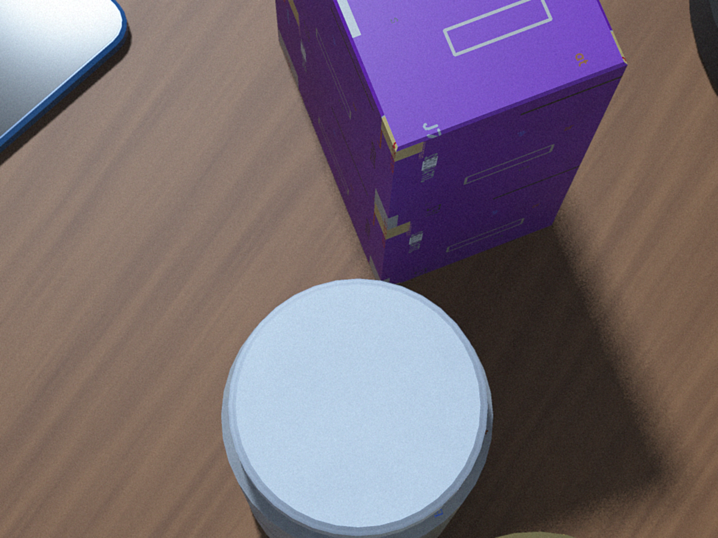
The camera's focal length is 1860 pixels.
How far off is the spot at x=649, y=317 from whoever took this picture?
Its depth is about 60.2 cm.
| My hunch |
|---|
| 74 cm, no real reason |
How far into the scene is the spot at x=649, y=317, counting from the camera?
Somewhere near 60.2 cm.
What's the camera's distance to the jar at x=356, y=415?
The jar at x=356, y=415 sits about 46.4 cm away.
